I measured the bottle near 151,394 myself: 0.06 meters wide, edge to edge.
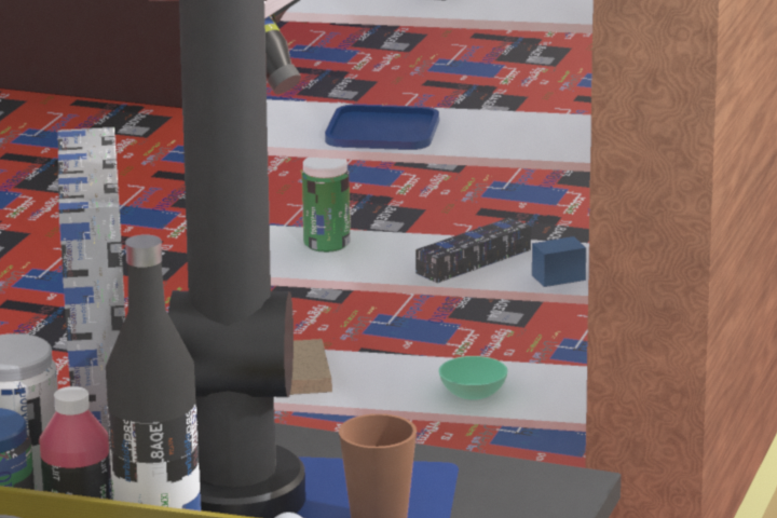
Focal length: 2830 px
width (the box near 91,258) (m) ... 0.04
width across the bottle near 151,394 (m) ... 0.06
